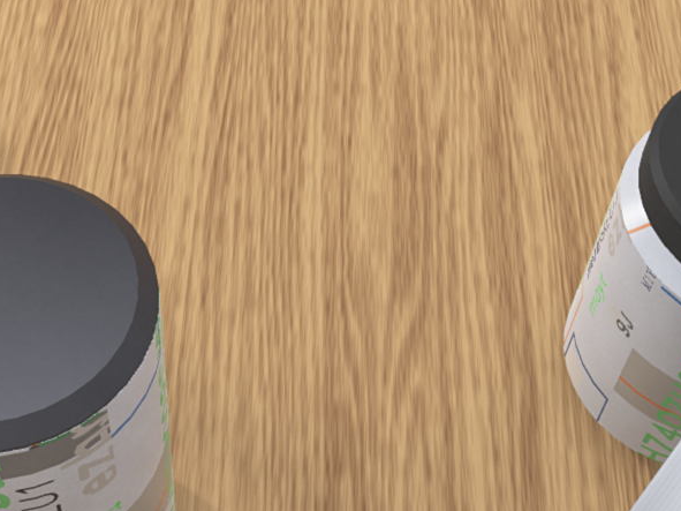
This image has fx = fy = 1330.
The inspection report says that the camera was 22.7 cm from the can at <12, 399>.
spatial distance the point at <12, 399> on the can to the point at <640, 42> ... 27.8 cm
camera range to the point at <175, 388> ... 35.3 cm
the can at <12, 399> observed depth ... 22.7 cm
